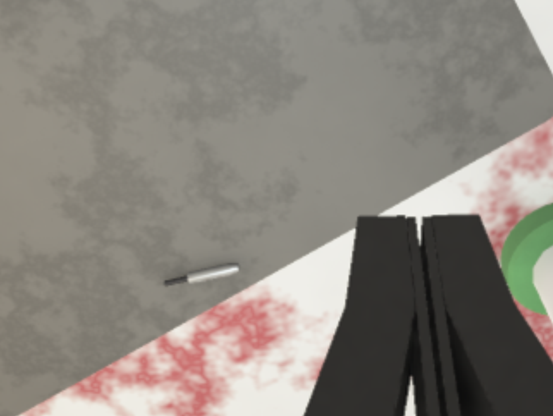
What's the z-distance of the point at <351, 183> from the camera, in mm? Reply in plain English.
I'd estimate 457 mm.
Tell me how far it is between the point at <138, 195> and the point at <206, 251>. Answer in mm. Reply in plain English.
The distance is about 62 mm.
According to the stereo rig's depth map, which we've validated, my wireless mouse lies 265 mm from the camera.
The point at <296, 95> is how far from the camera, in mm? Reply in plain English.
The camera is 423 mm from the point at <296, 95>.
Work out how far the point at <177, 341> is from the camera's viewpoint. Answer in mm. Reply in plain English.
Maybe 535 mm.
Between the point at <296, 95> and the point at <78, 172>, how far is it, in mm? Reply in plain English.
approx 148 mm
